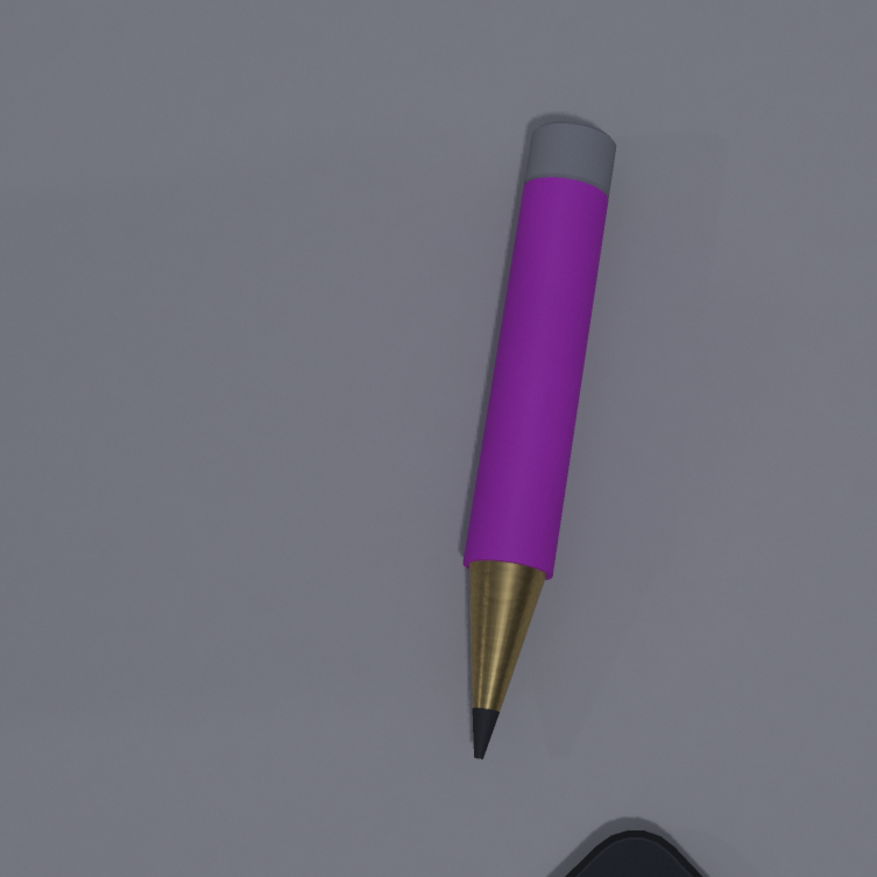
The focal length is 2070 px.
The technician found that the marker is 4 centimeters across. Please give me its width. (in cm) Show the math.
Physical size = 4.0 cm, as given
So the width is 4.0 cm.
